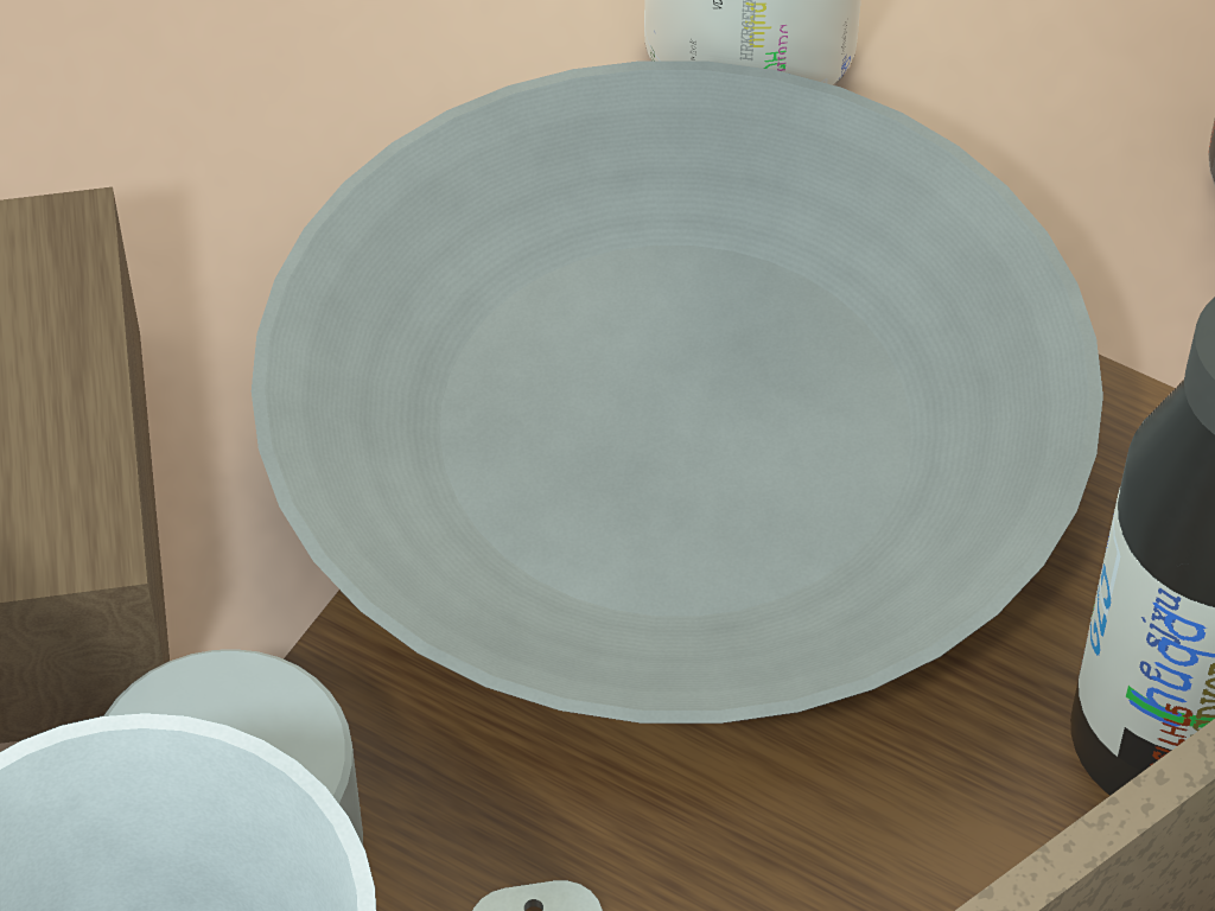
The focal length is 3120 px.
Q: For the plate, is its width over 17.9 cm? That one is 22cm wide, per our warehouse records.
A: yes
